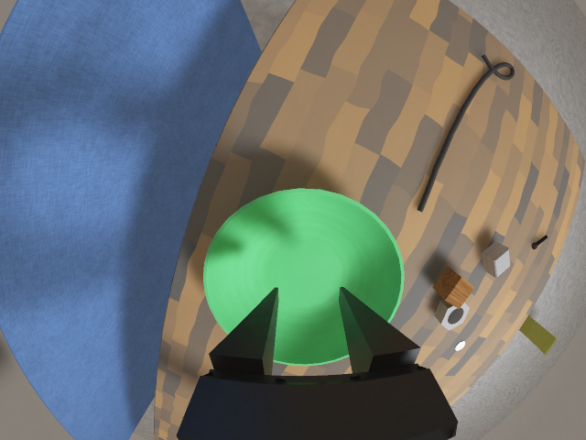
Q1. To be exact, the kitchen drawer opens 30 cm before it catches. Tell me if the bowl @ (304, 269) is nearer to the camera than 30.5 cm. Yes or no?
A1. yes

